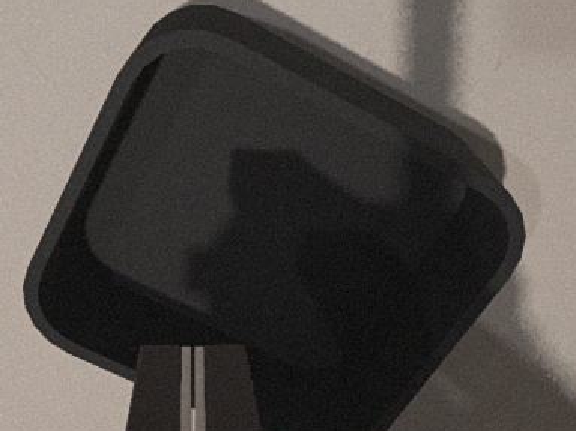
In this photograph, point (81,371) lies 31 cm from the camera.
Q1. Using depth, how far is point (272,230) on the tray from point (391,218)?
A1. 4.6 cm

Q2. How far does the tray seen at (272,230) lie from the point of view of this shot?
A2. 28.3 cm

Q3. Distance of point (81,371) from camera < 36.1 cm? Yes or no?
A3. yes

